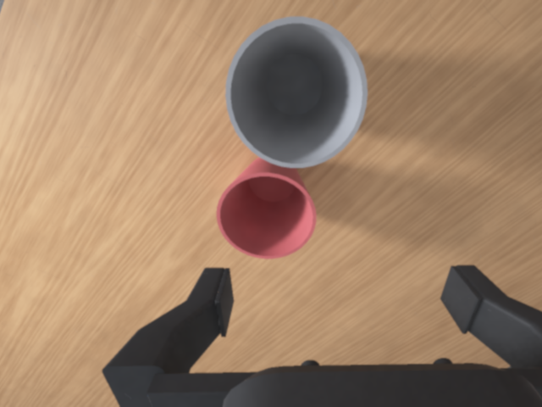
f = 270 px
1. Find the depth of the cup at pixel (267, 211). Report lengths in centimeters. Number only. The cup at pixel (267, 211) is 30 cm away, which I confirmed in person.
30
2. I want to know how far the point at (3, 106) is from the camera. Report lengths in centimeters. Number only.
29.2
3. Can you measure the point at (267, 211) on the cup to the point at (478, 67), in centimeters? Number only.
24.7
